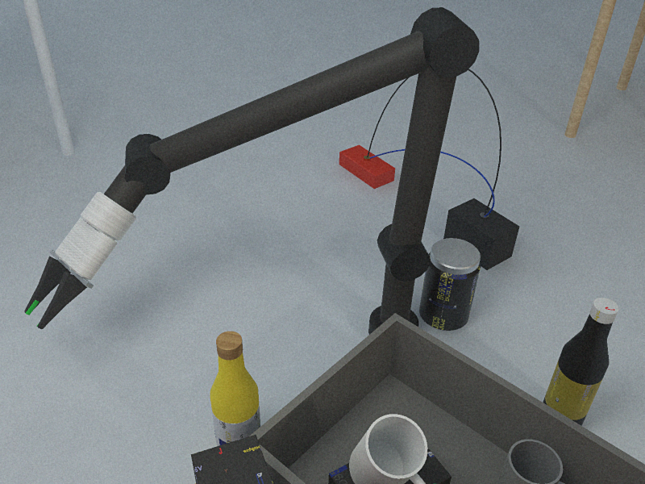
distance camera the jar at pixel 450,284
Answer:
1007 mm
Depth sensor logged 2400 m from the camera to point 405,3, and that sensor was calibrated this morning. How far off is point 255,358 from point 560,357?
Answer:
459 mm
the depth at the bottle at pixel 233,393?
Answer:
763 mm
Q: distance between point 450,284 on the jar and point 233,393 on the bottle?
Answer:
410 mm
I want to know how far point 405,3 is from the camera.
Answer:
That 2400 m doesn't fit this picture. I'd estimate 2440 mm.
